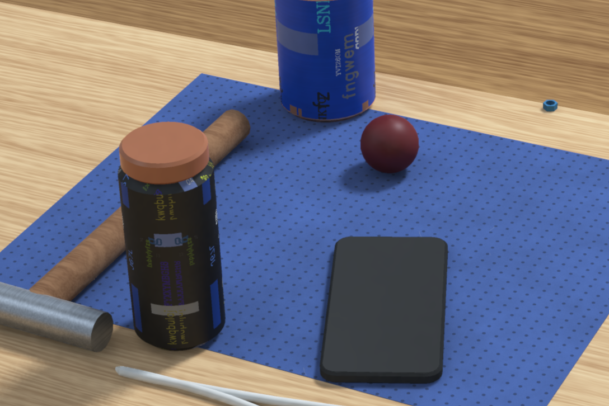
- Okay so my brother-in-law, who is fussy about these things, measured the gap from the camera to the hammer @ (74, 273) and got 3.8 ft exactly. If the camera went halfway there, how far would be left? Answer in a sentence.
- Going by the figure you gave, it's 1.9 ft.
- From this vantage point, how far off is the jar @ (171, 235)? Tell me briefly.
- 3.5 ft.
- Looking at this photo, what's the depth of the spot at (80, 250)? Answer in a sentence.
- The camera is 3.8 ft from the spot at (80, 250).
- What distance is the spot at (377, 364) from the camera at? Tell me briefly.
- 3.6 ft.
